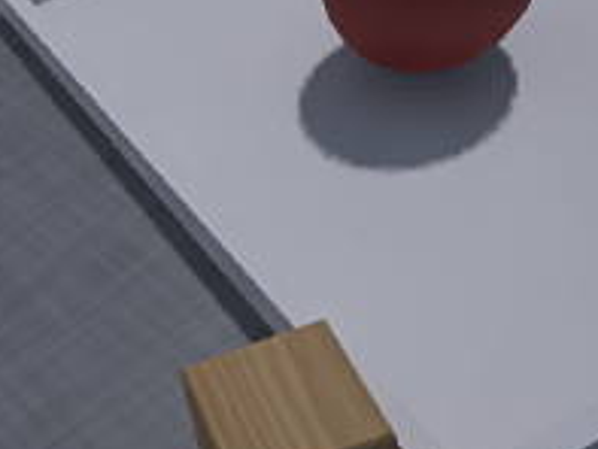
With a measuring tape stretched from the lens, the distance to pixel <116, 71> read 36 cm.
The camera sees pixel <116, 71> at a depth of 36 cm.
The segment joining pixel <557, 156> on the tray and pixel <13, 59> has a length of 21 cm.
